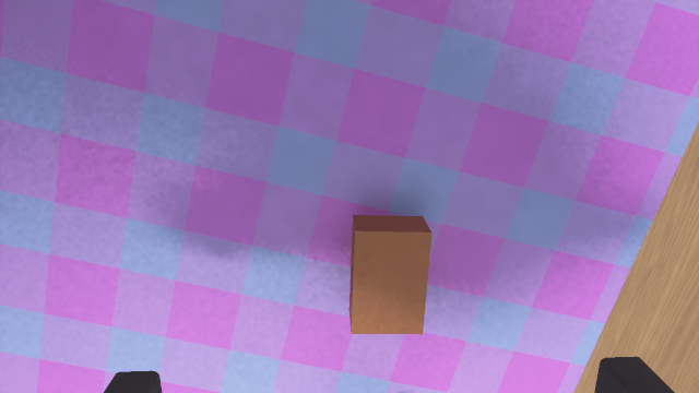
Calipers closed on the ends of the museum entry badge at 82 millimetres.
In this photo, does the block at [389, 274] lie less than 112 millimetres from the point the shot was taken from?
No

